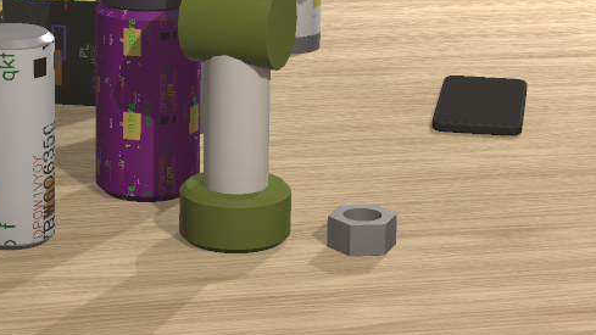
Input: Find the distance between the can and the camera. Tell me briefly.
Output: Relative to the camera, the can sits at a depth of 119.8 centimeters.
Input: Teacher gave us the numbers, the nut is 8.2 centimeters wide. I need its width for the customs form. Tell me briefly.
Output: For the nut, the width is 8.2 centimeters.
